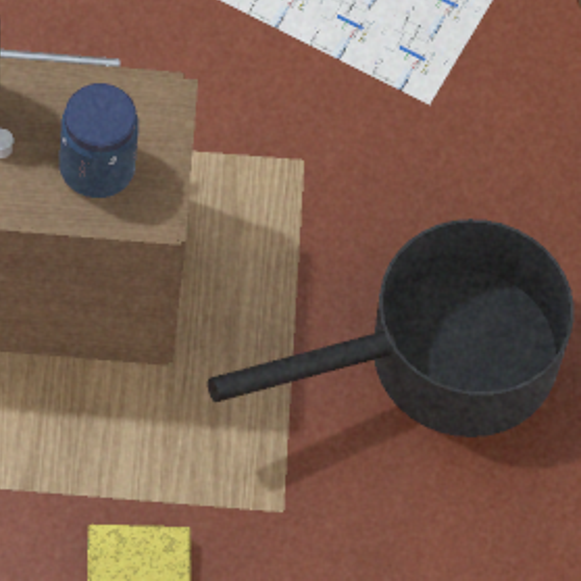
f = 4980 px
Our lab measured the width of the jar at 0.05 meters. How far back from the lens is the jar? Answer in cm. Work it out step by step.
Physical span ~ 5.0 cm, as given
Opposite edges: (60, 138), (135, 142)
Span in the image = sqrt((135 - 60)**2 + (142 - 138)**2) = 75 px
Depth = focal length * physical span / span in the image = 4980 * 5.0 / 75 = 332.0 cm
